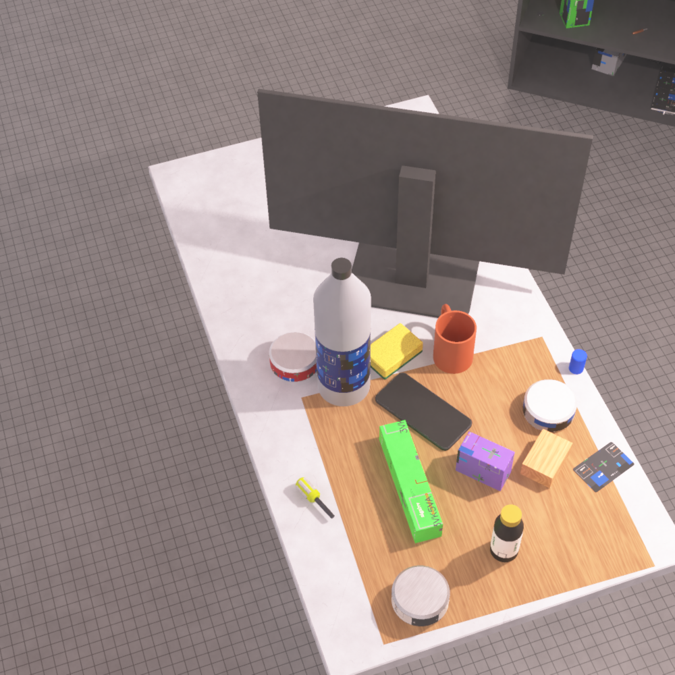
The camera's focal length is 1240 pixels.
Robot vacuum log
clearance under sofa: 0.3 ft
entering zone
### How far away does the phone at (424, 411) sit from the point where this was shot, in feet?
6.7 ft

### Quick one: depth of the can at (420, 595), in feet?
5.9 ft

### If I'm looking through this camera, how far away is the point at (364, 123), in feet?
6.3 ft

